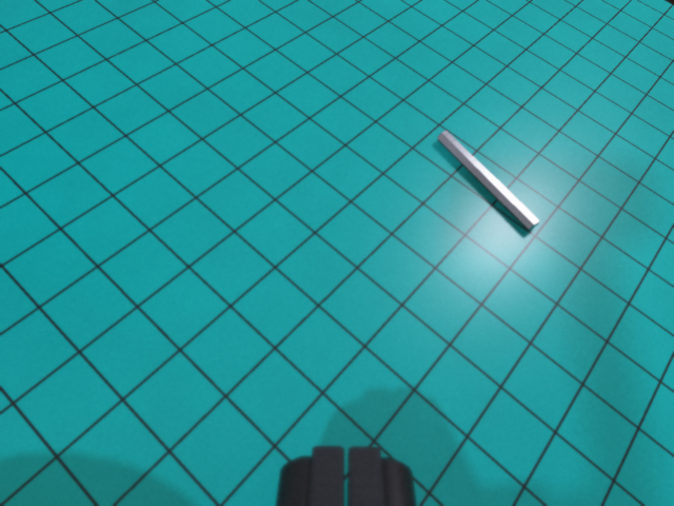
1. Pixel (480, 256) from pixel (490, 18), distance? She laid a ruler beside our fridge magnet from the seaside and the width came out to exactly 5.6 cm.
around 13 cm
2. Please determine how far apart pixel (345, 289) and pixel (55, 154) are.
around 10 cm
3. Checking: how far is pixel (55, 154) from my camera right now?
around 14.6 cm
